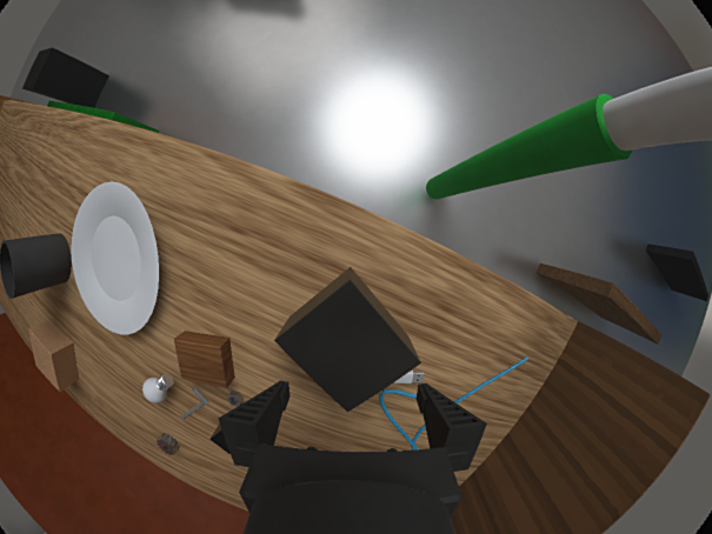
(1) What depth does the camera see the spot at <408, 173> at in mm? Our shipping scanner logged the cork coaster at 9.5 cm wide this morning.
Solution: 1020 mm.
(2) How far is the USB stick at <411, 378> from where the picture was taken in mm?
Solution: 251 mm.
